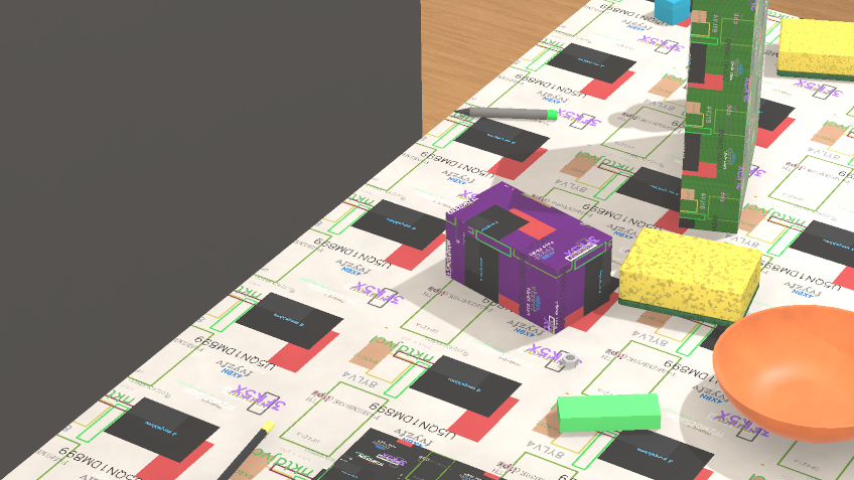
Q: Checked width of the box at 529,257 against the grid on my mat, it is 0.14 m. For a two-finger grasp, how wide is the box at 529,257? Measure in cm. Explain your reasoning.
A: Physical size = 14.0 cm (your figure)
There's nothing to calculate: the width is 14.0 cm.
